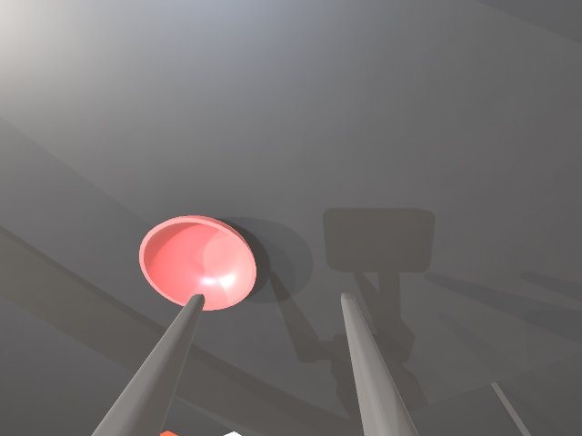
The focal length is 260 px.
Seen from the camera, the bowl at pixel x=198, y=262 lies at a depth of 20.7 centimetres.
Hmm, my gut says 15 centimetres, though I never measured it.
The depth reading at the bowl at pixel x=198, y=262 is 20.7 centimetres.
